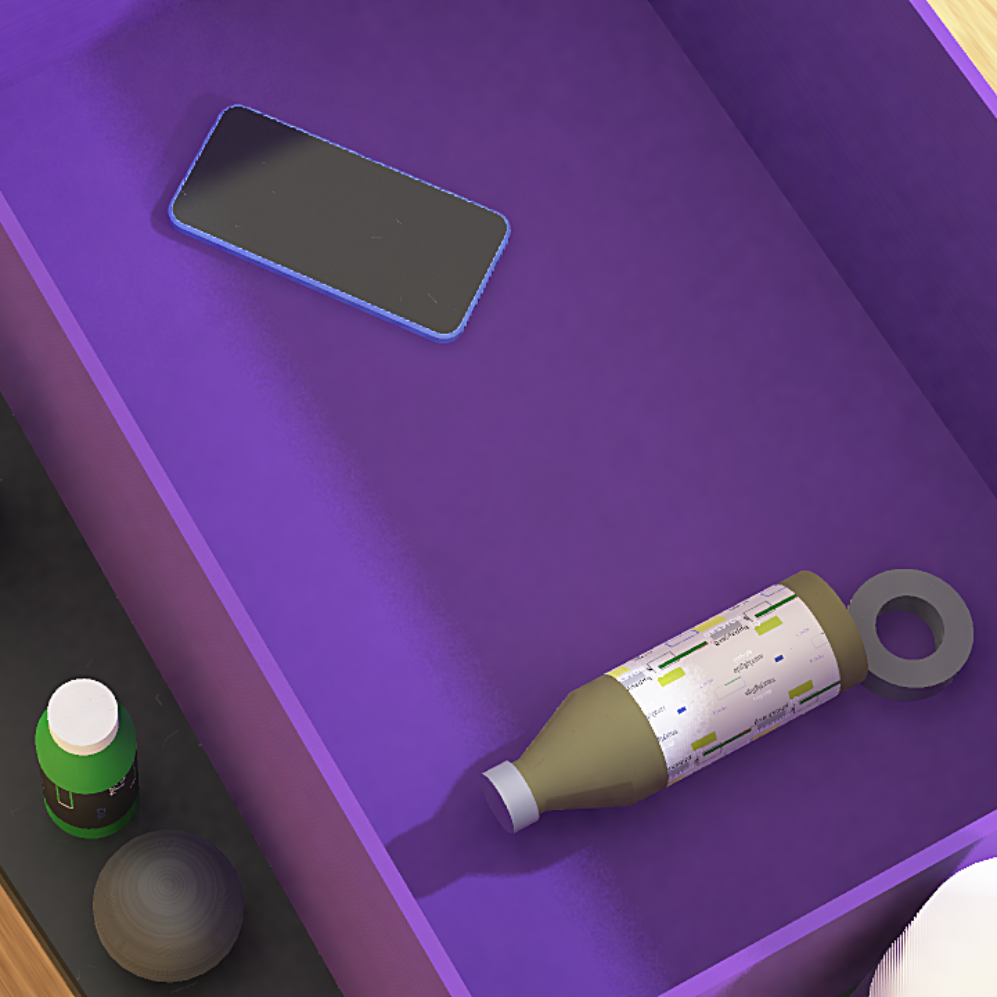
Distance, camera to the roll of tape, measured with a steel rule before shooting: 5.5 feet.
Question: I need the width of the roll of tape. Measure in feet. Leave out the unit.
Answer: 0.2

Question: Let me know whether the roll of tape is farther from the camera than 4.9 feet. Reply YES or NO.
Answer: YES.

